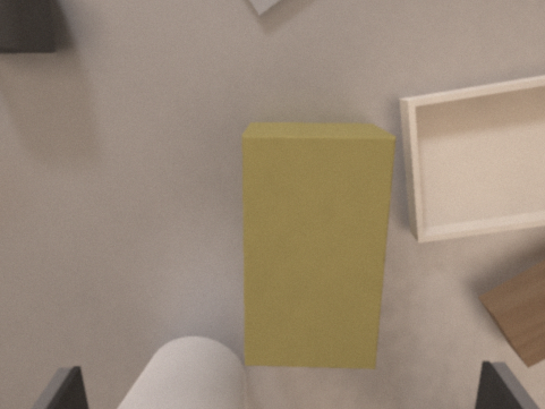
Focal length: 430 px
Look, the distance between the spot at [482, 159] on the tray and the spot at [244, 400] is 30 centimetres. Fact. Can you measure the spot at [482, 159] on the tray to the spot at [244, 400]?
Measured point to point, the spot at [482, 159] on the tray and the spot at [244, 400] are 30 centimetres apart.
